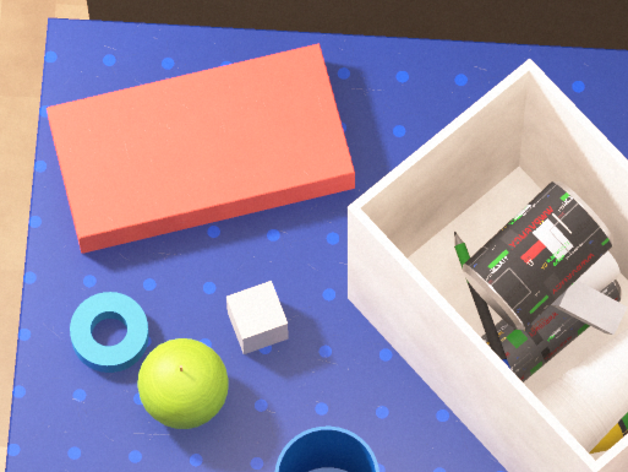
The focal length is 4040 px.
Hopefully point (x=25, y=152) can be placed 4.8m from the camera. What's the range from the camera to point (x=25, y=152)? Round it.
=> 4.3m
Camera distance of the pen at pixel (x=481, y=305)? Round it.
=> 3.4m
